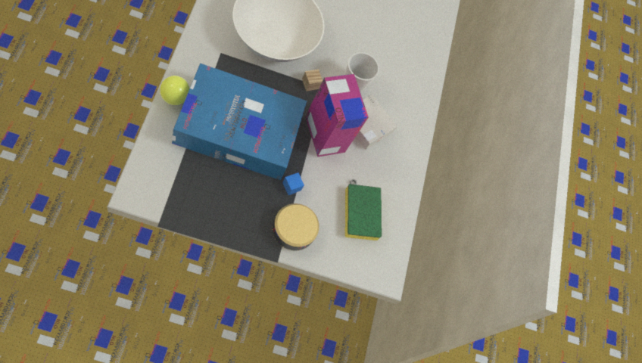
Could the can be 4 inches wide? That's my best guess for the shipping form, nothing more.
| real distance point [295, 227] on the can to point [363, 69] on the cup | 15 inches |
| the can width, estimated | 3 inches |
